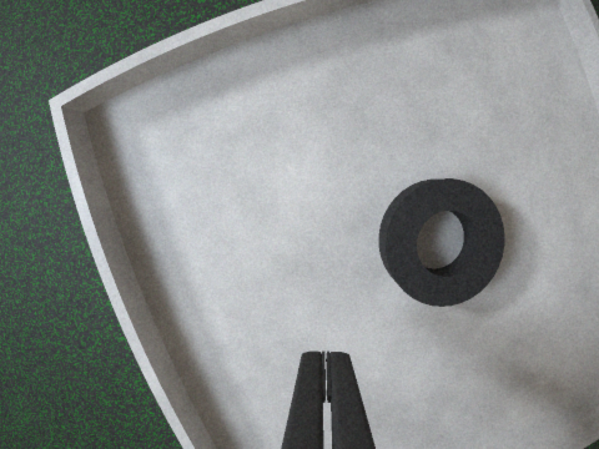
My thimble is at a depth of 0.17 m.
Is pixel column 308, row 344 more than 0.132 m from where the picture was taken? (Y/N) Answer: Y
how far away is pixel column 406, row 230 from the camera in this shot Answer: About 0.176 m
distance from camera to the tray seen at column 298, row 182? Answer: About 0.194 m
